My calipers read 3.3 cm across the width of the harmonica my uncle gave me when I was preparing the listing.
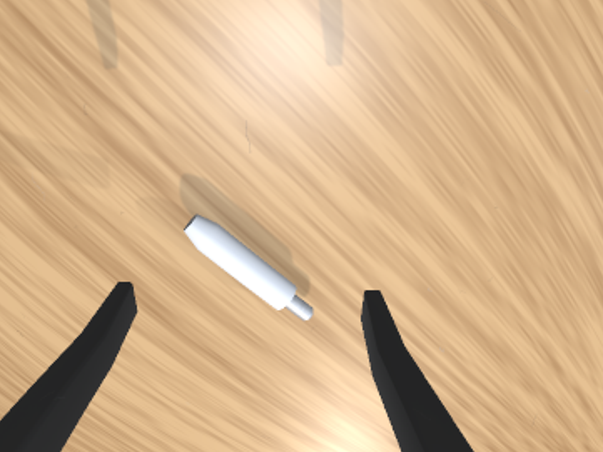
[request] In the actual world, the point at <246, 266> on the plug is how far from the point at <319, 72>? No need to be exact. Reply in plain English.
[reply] roughly 6 cm
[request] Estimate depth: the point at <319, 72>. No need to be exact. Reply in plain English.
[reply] I'd estimate 12 cm.
